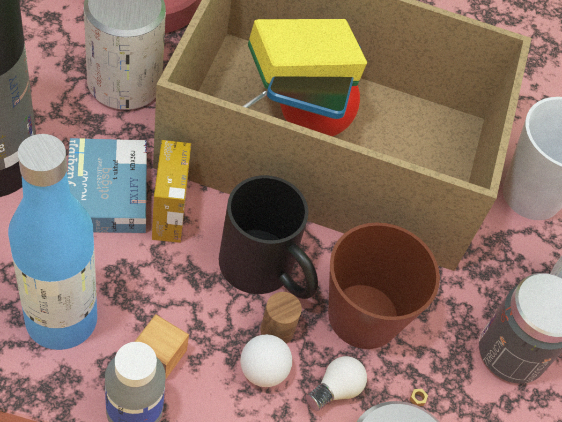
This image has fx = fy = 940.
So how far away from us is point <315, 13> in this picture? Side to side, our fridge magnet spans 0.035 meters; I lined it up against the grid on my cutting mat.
0.936 meters

